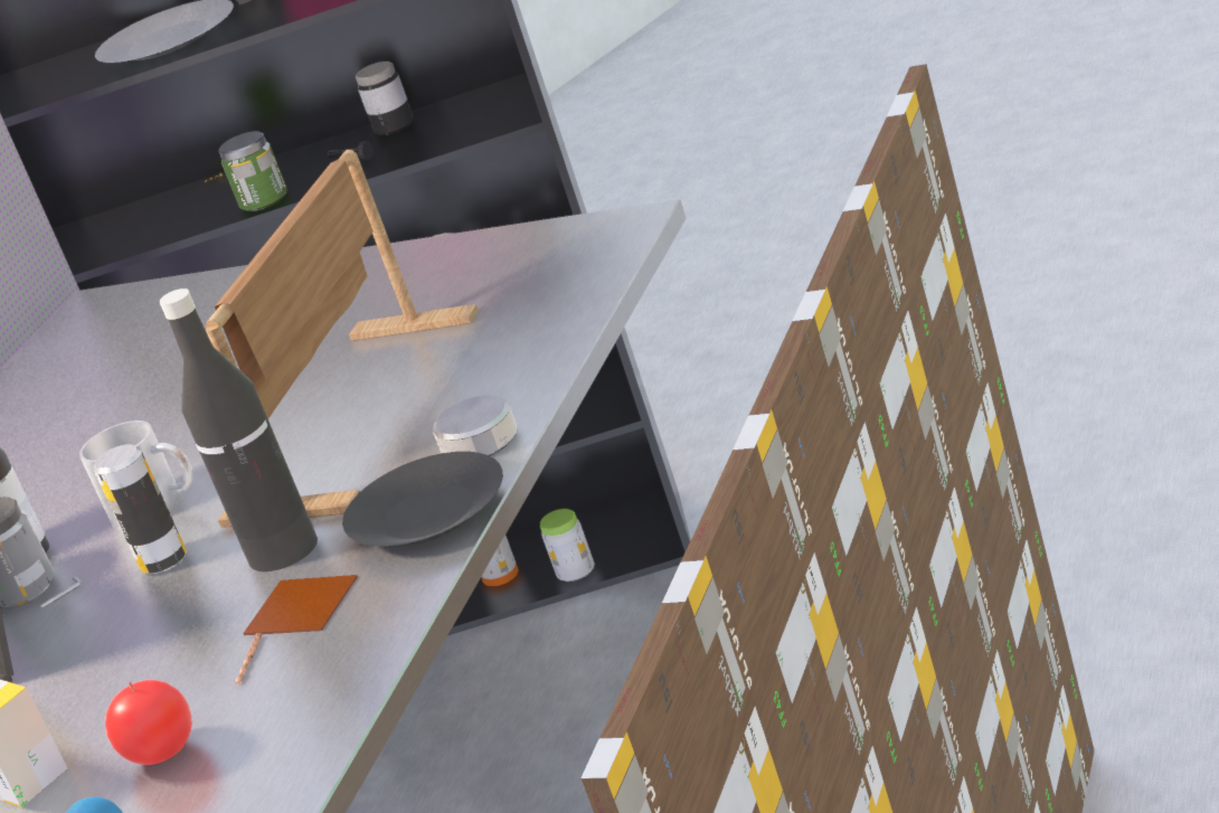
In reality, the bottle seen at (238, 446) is 0.08 m wide.
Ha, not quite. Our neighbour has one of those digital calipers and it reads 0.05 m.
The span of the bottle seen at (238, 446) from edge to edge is 0.05 m.
